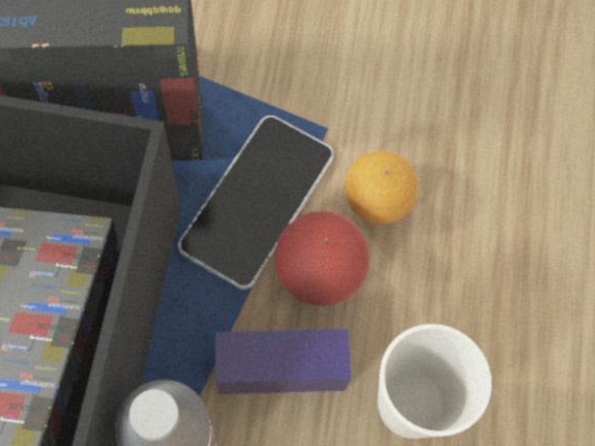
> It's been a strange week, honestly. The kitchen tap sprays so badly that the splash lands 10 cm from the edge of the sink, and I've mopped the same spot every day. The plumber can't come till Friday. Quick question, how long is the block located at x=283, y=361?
10.5 cm
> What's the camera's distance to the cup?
75.3 cm
